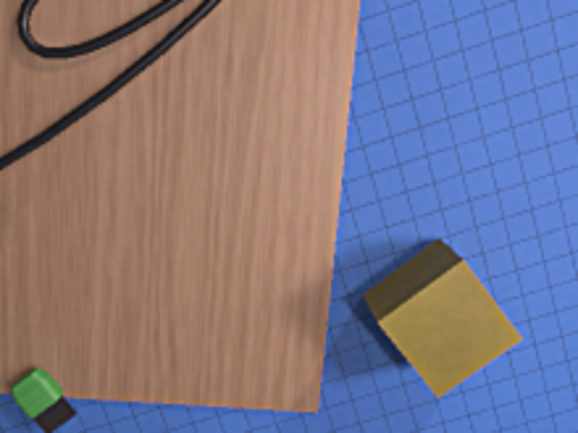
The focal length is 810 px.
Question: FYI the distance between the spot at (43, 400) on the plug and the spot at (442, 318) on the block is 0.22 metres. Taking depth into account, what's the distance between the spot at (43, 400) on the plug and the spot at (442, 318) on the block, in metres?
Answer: 0.22 metres.

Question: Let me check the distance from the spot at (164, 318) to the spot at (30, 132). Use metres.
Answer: 0.123 metres.

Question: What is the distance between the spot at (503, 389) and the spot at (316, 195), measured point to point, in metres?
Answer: 0.158 metres.

